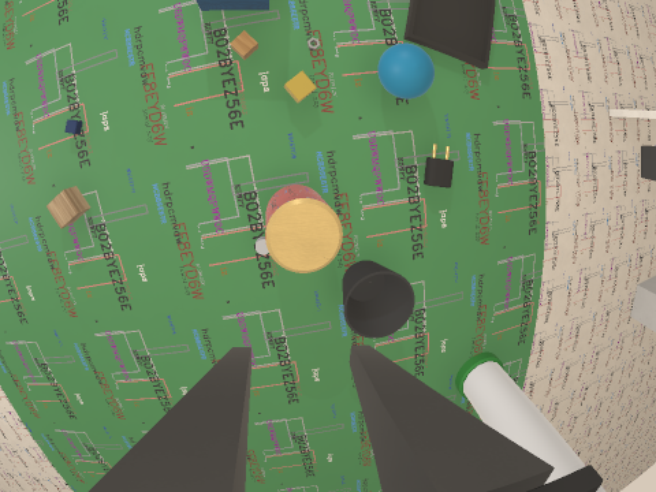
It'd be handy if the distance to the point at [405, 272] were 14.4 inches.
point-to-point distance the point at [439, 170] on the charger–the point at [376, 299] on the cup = 7.5 inches
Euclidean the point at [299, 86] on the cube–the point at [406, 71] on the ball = 4.7 inches
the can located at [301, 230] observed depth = 13.1 inches
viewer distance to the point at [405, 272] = 19.2 inches
